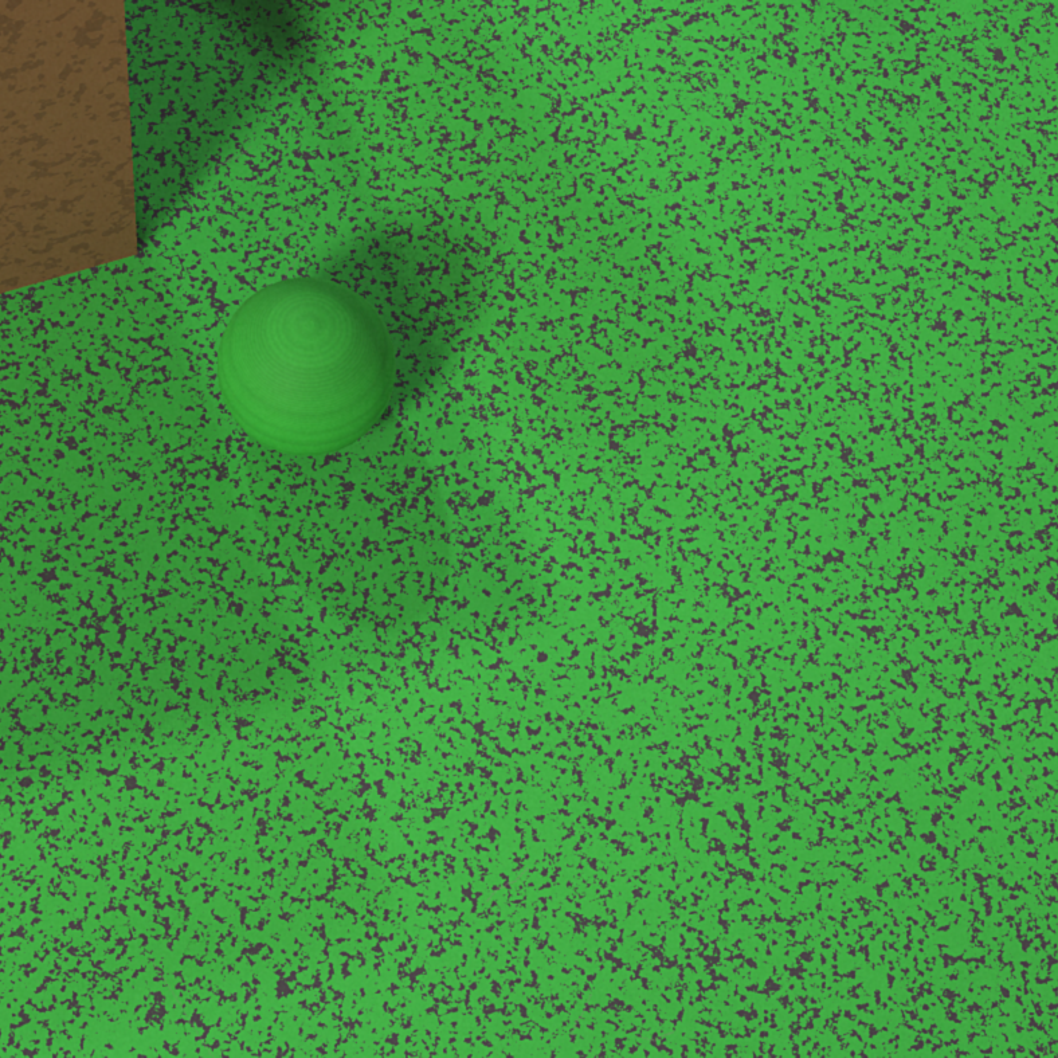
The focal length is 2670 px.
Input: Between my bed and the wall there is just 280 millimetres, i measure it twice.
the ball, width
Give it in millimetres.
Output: That'd be about 39 millimetres.
